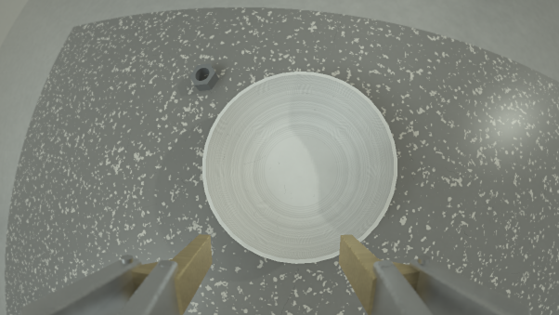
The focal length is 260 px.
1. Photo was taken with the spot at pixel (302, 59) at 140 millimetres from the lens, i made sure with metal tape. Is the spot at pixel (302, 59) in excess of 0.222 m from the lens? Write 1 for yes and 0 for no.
0
